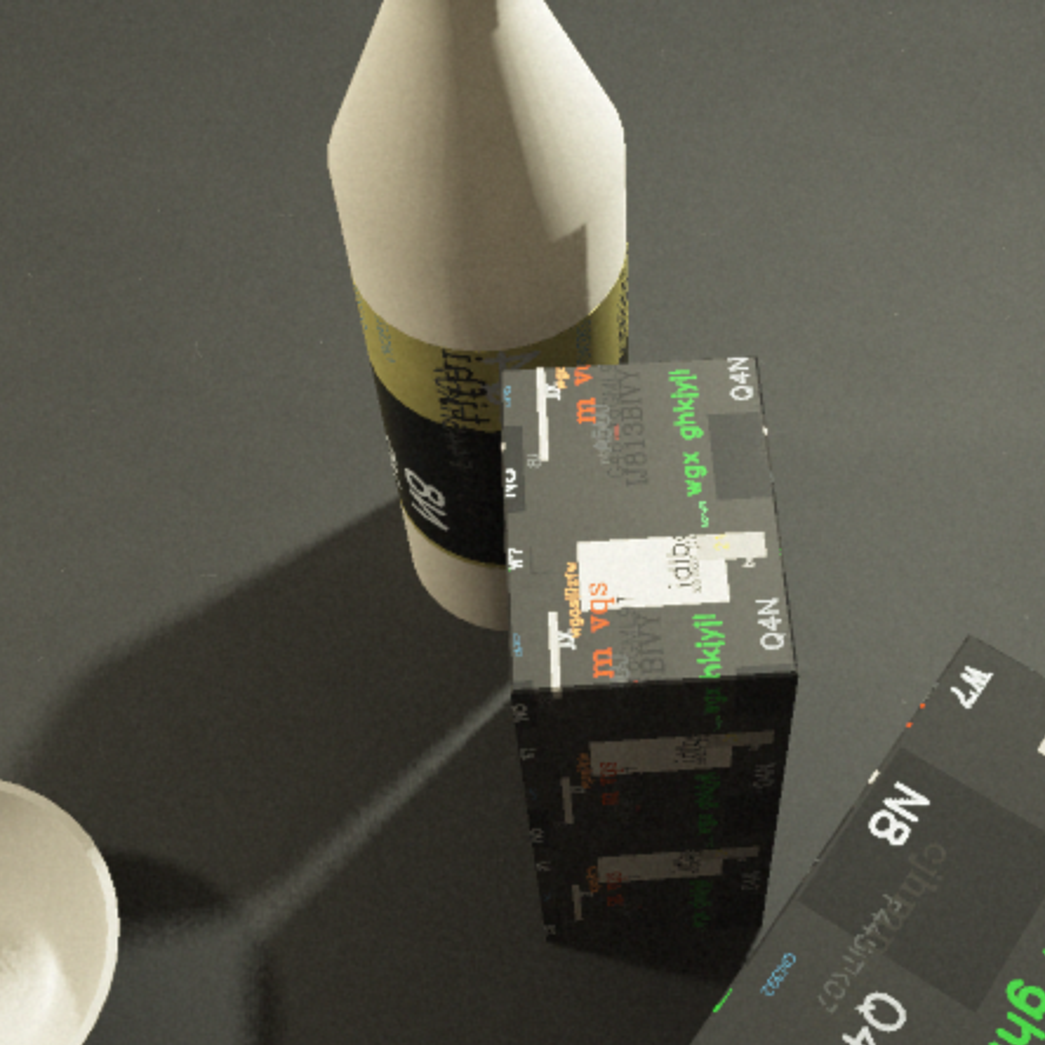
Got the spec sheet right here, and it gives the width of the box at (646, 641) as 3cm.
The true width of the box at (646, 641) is 3cm.
